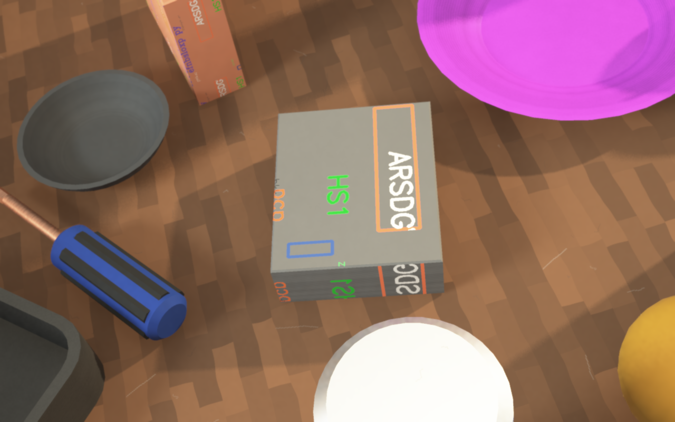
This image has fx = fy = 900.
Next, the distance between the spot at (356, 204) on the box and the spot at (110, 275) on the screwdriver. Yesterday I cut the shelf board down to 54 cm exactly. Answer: ~11.5 cm
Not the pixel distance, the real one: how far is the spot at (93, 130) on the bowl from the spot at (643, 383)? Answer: ~30.7 cm
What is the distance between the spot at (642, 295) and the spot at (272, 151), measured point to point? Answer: ~19.4 cm
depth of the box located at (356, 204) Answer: ~40.4 cm
